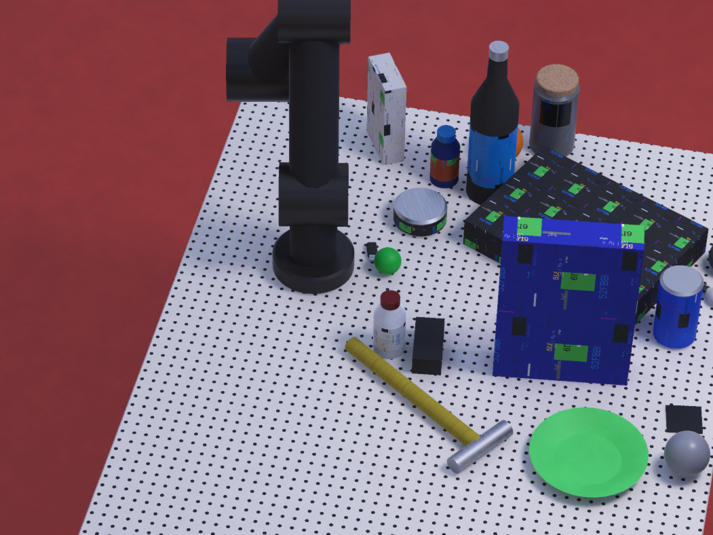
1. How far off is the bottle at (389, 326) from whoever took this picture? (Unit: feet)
13 feet
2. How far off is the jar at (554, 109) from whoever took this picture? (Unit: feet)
13.9 feet
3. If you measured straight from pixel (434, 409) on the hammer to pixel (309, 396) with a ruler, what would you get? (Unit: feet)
0.6 feet
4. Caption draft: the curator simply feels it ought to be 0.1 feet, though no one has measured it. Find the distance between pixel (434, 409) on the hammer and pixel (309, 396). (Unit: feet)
0.6 feet
